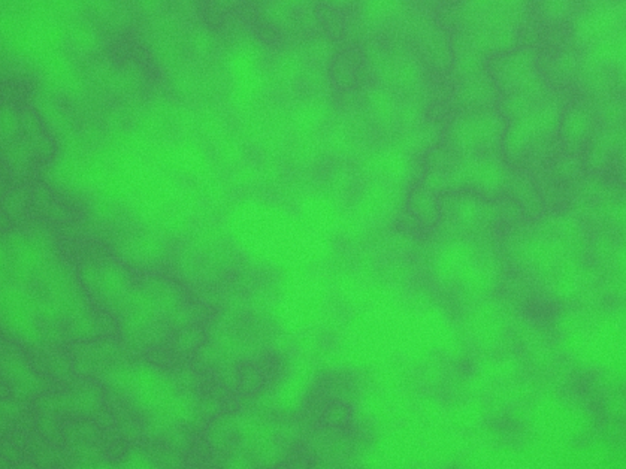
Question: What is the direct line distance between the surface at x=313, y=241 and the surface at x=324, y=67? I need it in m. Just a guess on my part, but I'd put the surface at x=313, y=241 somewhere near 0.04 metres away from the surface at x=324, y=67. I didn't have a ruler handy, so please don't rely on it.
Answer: 0.035 metres

